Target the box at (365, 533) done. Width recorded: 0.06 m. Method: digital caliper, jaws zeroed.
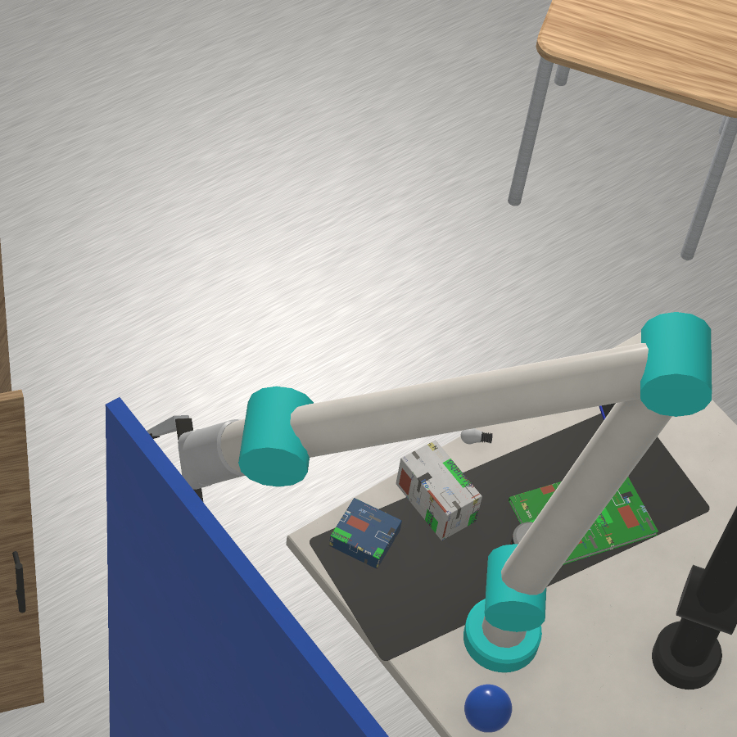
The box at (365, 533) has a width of 0.06 m.
